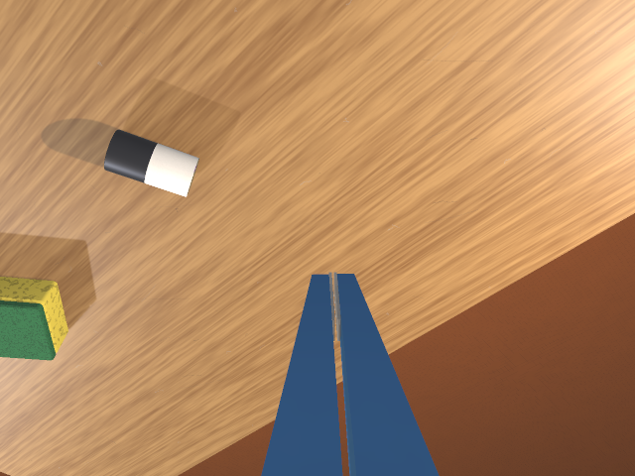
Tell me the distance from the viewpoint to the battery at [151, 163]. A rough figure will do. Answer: 28 centimetres
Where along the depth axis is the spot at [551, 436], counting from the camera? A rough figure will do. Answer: 191 centimetres
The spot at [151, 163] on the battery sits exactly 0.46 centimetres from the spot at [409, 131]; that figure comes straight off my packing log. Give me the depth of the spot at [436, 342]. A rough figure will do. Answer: 156 centimetres
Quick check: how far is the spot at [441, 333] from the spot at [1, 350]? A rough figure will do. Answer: 136 centimetres
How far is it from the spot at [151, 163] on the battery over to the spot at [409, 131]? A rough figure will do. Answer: I think there's been a mix-up: it looks like 16 centimetres, not 0.46 centimetres.
